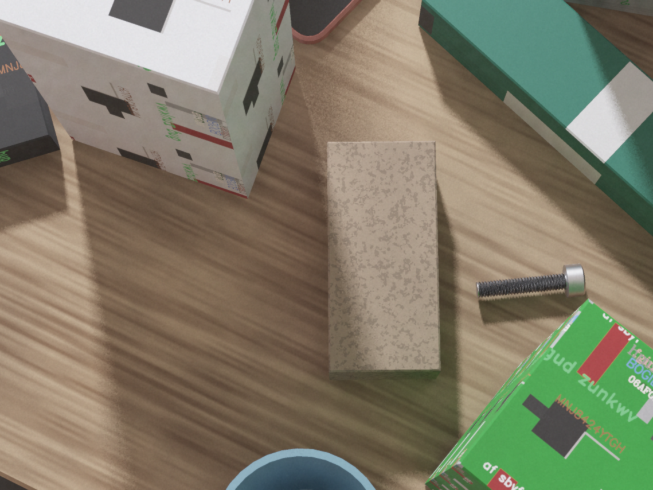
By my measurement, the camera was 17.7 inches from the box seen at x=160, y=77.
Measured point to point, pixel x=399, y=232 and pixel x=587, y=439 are 6.5 inches apart.
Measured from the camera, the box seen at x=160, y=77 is 17.7 inches away.
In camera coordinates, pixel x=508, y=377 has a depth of 22.4 inches.
